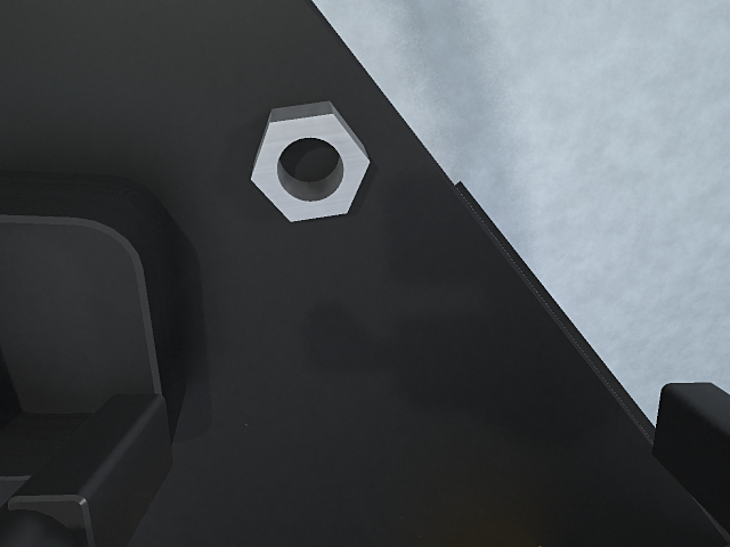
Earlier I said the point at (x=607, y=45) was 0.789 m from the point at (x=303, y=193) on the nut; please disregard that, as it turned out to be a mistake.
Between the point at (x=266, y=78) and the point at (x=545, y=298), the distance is 0.648 m.
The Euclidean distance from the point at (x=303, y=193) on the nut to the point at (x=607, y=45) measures 1.075 m.
